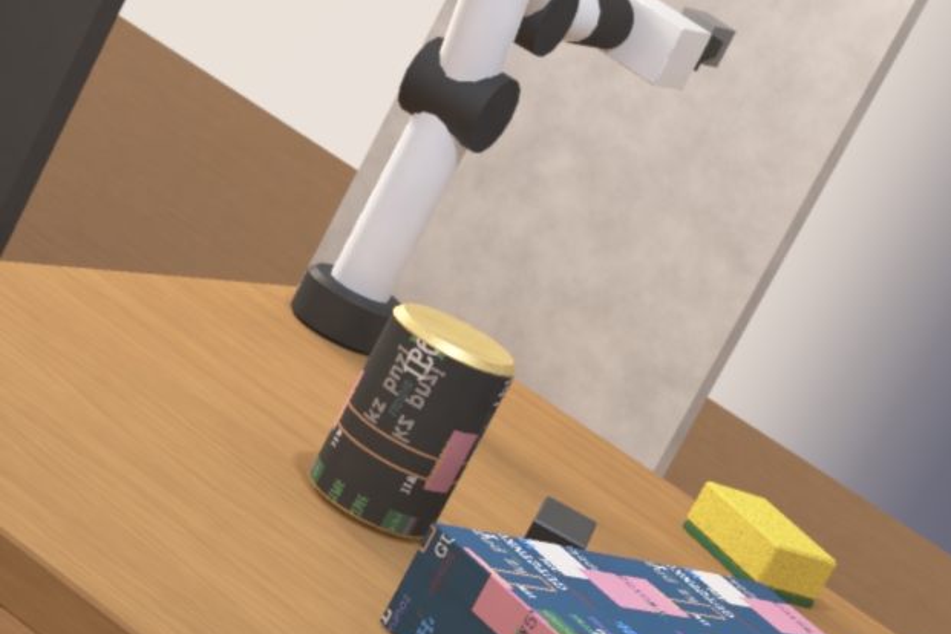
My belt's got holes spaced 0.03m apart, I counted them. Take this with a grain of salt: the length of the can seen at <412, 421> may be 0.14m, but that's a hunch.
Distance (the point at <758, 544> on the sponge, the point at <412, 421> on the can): 0.36m
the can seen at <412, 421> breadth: 0.07m
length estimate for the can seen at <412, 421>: 0.12m
